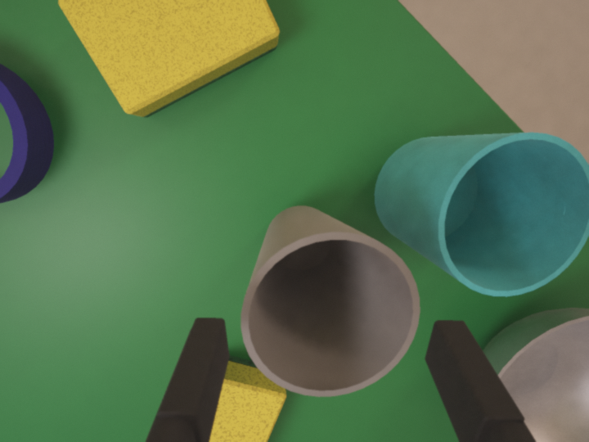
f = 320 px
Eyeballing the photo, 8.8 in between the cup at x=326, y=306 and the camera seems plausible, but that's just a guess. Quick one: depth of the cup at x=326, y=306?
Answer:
7.6 in
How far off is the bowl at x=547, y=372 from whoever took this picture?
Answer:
11.2 in
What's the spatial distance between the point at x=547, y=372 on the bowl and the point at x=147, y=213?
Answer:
14.2 in
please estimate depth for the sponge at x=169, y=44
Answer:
6.8 in
